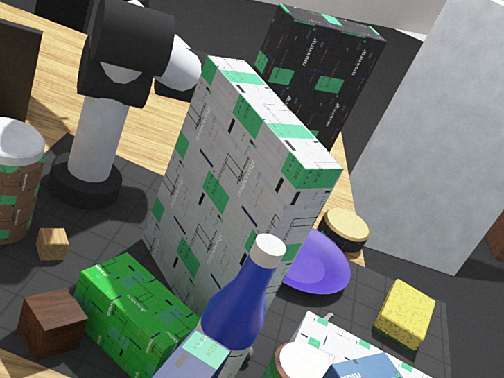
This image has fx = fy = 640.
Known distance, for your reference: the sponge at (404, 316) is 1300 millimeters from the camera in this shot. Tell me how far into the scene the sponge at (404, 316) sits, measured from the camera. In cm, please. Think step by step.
Distance = 130.0 cm, as given
There's nothing to calculate: the depth is 130.0 cm.
